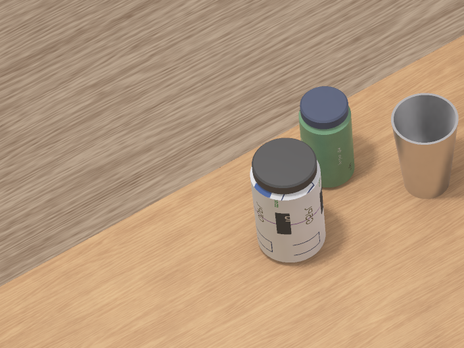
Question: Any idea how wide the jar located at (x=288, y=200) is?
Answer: 8 centimetres.

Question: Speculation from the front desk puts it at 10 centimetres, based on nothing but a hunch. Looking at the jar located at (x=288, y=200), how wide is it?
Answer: 8 centimetres.

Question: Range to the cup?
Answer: 298 centimetres.

